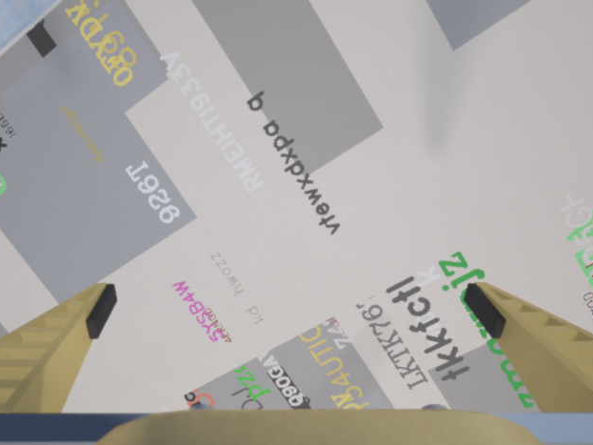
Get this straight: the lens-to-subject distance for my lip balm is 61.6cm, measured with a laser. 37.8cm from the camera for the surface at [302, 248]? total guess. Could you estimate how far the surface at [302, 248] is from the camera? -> Maybe 13.4cm.
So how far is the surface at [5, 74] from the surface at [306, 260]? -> Looks like 11.7cm.
